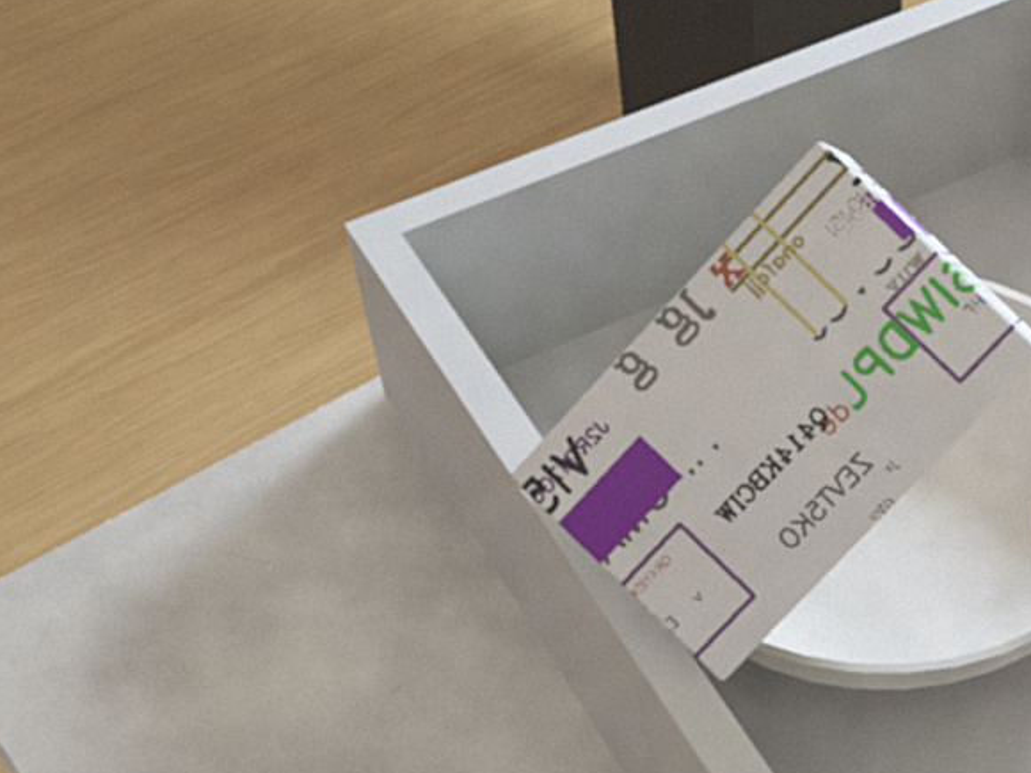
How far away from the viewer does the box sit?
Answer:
53.5 cm
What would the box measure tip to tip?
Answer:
11.6 cm
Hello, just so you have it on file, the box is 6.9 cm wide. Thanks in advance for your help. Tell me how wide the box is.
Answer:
6.9 cm
